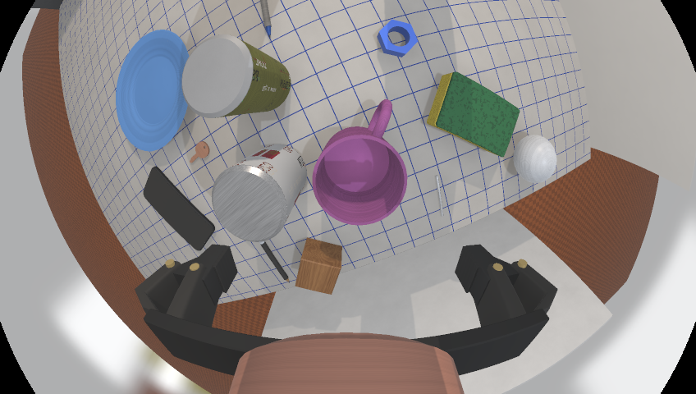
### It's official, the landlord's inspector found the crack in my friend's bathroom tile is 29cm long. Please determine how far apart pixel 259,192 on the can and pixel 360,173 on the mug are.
14cm

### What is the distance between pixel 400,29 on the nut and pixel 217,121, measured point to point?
25cm

